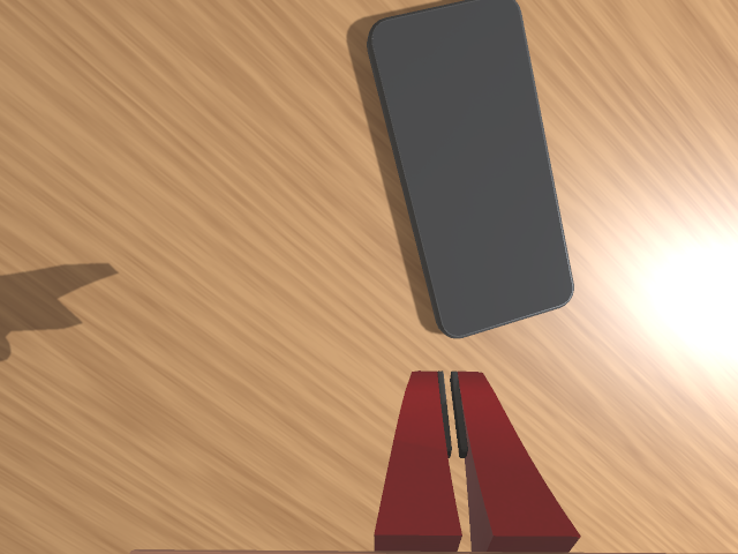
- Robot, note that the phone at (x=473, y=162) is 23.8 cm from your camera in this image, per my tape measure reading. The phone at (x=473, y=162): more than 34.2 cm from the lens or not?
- No
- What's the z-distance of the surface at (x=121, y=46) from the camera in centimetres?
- 22.4 cm
